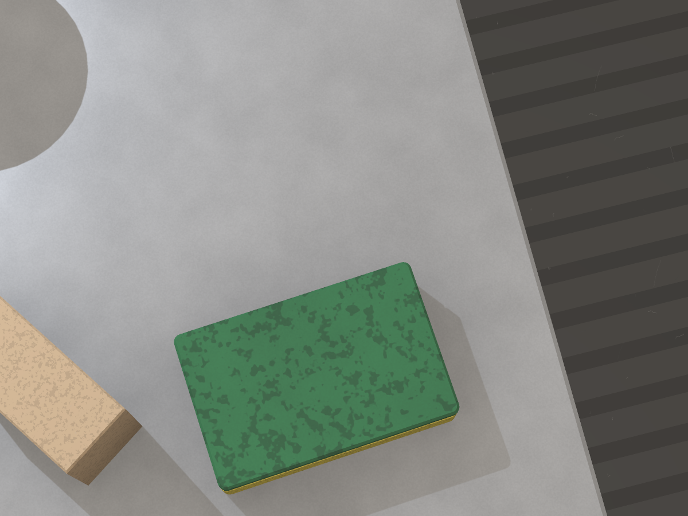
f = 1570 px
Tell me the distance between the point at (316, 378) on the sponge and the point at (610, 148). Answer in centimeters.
97.7 cm
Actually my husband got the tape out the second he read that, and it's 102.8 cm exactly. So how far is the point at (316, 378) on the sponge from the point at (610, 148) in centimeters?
102.8 cm
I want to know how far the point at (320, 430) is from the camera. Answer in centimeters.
63.3 cm
